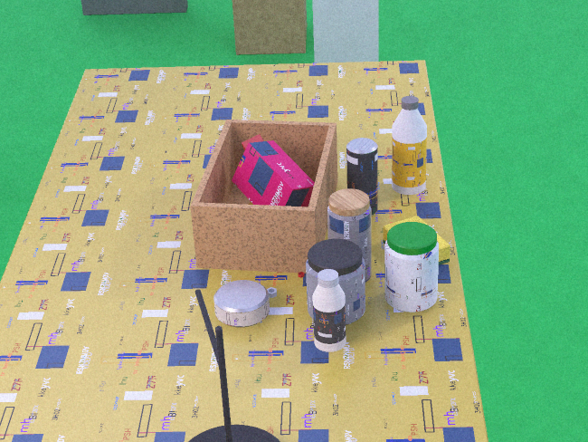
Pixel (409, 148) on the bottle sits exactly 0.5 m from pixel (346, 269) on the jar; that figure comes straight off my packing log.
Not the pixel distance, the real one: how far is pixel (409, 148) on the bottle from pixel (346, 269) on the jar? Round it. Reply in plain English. I get 0.5 m.
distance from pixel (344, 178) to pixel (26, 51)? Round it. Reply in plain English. 3.9 m
